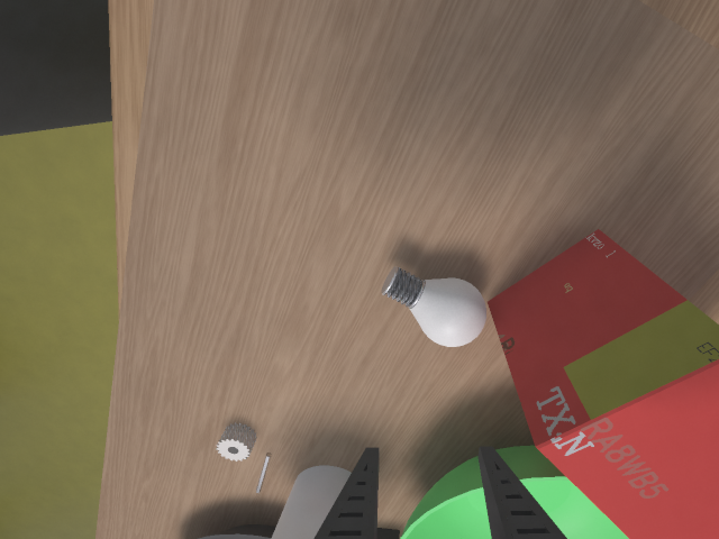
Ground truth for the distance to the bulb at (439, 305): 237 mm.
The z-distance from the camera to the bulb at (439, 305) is 237 mm.
